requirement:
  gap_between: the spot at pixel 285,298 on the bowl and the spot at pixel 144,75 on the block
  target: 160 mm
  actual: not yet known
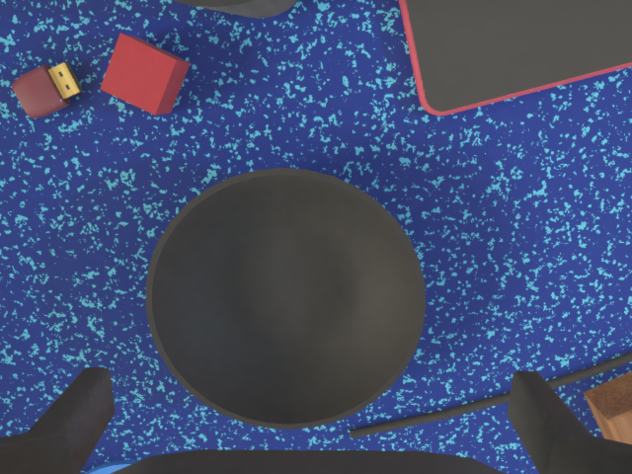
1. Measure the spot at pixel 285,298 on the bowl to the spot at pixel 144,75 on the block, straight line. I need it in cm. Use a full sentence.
The spot at pixel 285,298 on the bowl and the spot at pixel 144,75 on the block are 12.6 centimetres apart.
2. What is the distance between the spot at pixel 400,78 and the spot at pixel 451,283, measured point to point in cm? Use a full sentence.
Measured in 3D, the distance from the spot at pixel 400,78 to the spot at pixel 451,283 is 10.7 centimetres.
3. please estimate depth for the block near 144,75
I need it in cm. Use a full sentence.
Relative to the camera, the block near 144,75 sits at a depth of 23 centimetres.
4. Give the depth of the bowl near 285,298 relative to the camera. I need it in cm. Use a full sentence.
The camera is separated from the bowl near 285,298 by 27.9 centimetres.
